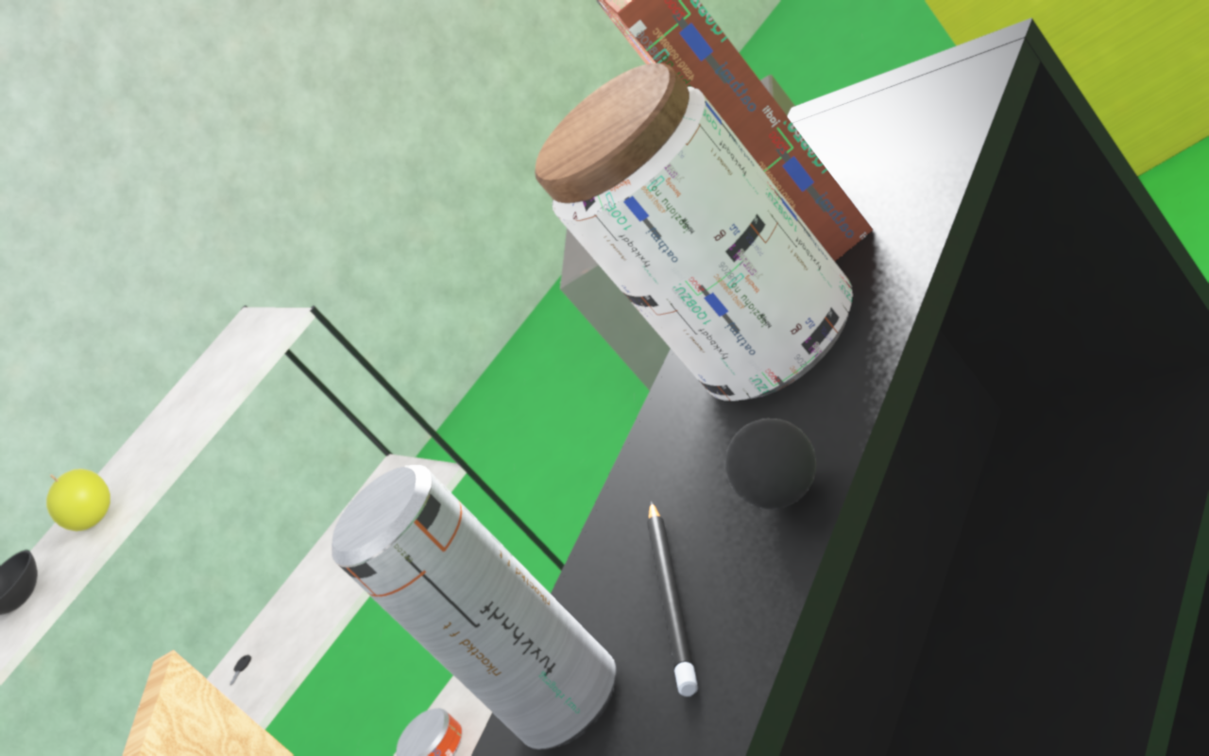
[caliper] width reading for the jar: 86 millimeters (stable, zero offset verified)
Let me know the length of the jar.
167 millimeters

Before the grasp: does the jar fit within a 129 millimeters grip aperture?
yes

